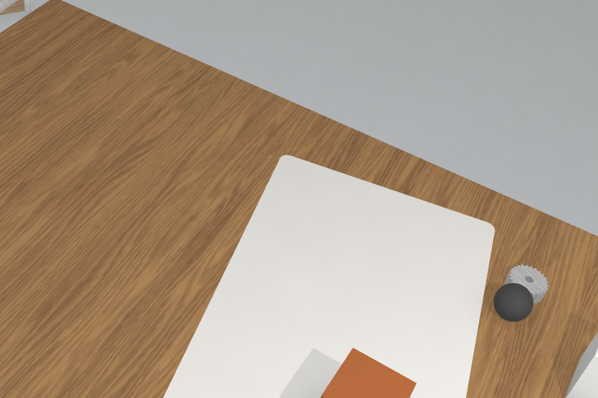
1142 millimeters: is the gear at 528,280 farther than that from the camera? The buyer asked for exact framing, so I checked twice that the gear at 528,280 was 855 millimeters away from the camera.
No.
